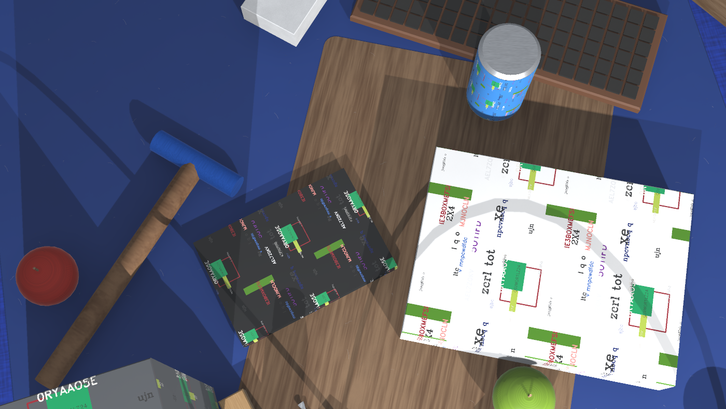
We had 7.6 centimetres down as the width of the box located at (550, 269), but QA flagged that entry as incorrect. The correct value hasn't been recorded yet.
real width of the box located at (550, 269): 28.2 centimetres
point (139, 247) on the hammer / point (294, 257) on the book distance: 17 centimetres
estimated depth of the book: 96.6 centimetres
